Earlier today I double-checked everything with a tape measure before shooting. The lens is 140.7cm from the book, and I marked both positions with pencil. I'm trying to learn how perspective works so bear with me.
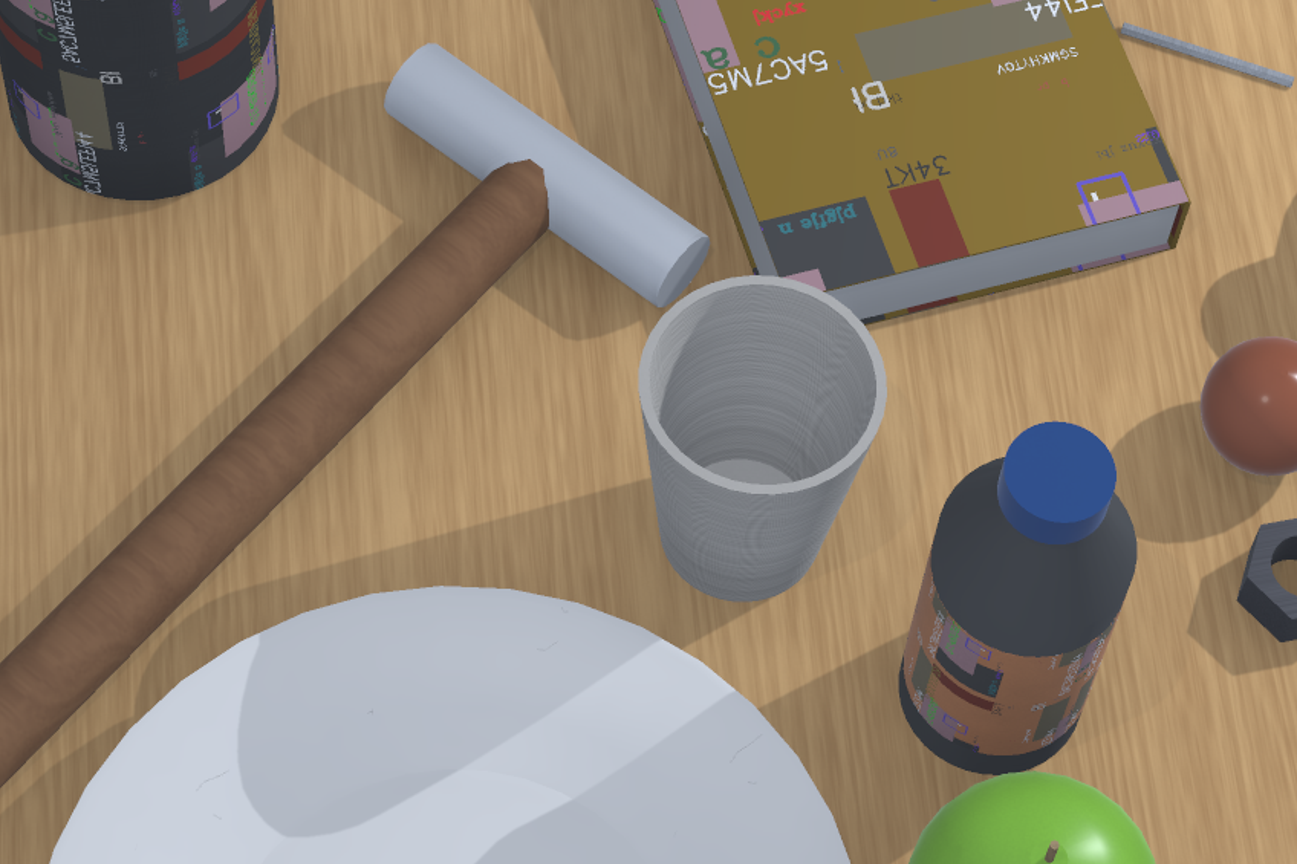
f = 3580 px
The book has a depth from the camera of 140.7cm.
